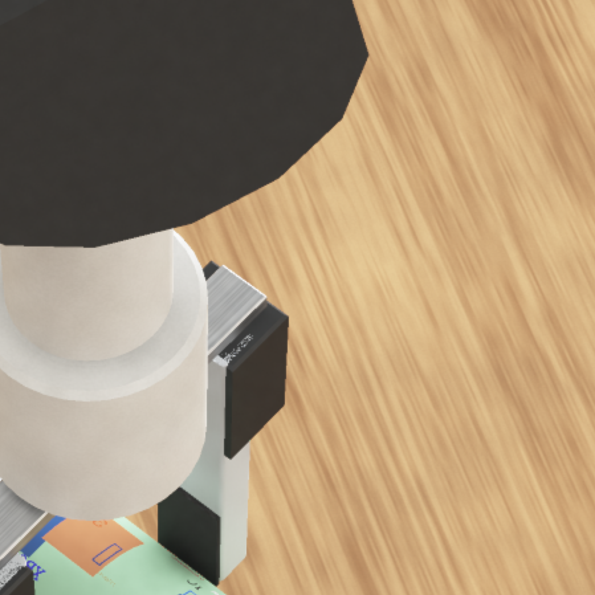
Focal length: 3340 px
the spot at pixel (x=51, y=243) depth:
27.8 inches
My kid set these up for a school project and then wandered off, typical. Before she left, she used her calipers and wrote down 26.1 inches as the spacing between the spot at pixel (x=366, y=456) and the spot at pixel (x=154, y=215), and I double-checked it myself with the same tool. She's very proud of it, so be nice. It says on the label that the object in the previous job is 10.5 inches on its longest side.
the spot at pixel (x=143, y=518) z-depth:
53 inches
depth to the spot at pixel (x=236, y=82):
26.6 inches
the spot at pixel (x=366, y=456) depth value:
53.7 inches
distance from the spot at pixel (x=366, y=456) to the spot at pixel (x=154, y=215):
26.1 inches
